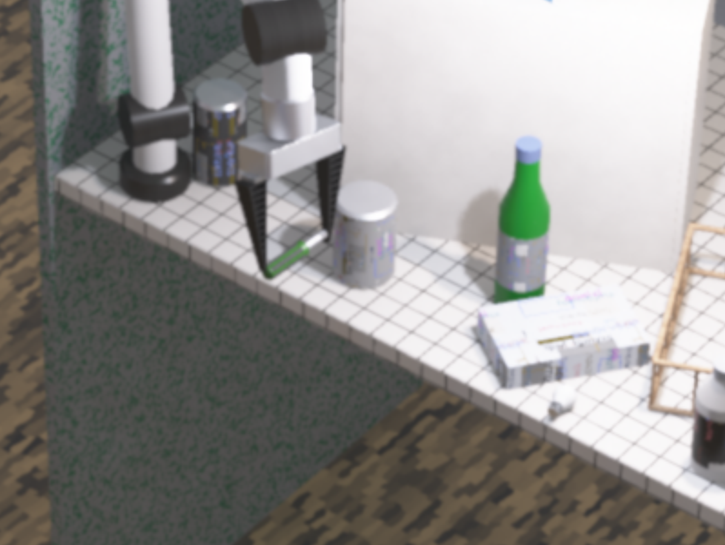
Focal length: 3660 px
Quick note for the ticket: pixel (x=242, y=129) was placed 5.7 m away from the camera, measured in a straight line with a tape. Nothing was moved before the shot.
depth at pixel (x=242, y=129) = 5.7 m
